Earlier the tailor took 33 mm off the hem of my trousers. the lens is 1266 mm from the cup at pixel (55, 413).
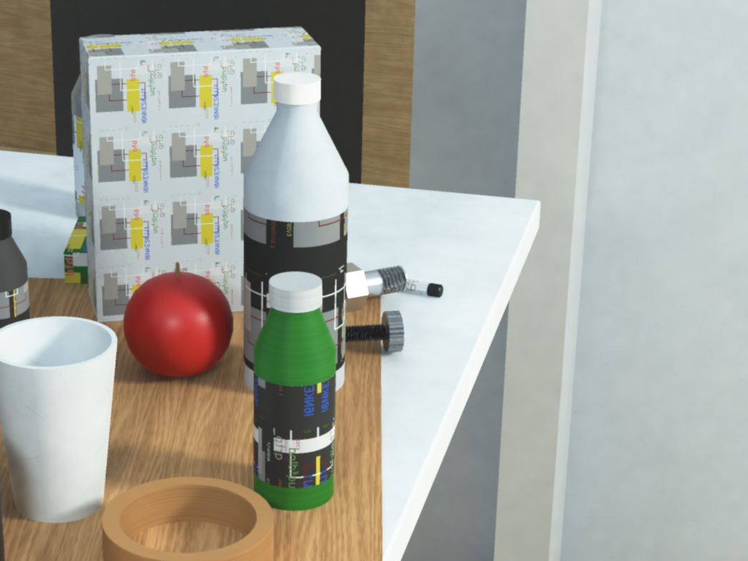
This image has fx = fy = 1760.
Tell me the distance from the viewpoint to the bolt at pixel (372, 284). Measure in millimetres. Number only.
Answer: 1685
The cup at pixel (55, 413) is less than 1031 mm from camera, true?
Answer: no
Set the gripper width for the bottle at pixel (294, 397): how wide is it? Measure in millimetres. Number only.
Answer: 60
